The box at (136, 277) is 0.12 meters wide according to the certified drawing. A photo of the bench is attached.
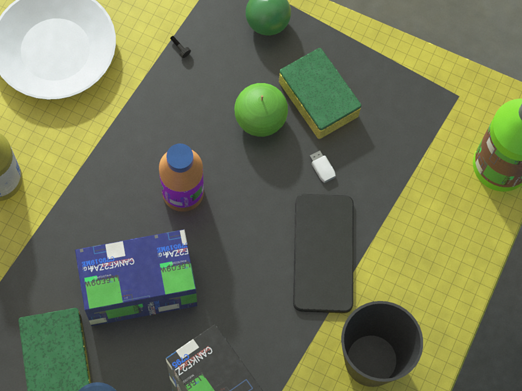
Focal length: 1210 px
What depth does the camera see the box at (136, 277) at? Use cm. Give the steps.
Physical size = 12.0 cm (from the question)
Edge pixels: (81, 288), (191, 267)
Apparent size = √((191 − 81)² + (288 − 267)²) = 112 px
Distance from the camera = focal length × physical size ÷ apparent size = 1210 × 12.0 ÷ 112 = 129.6 cm
